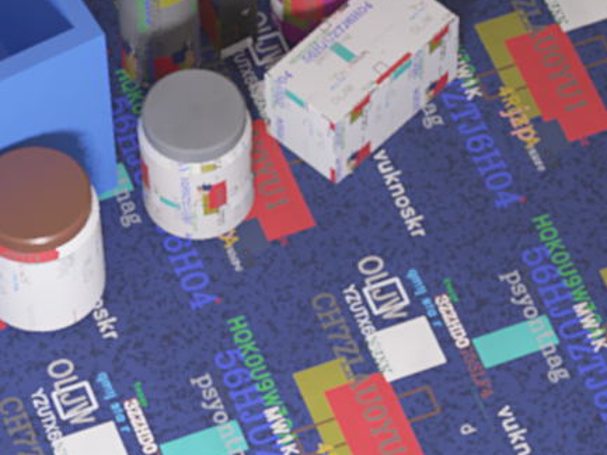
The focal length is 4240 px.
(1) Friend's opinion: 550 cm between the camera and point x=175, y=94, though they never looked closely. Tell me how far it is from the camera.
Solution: Its depth is about 272 cm.
